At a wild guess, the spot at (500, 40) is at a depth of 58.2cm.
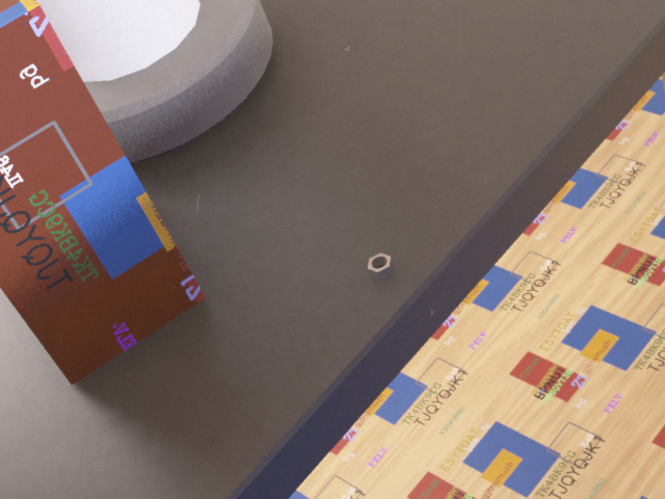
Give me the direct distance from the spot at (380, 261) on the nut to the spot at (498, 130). approx. 9cm
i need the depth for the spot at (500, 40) approx. 61.7cm
